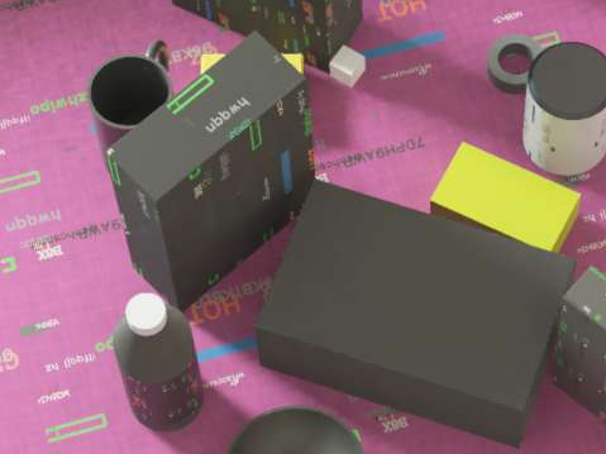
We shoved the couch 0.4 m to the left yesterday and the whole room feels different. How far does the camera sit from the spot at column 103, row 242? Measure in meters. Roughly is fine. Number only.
2.2
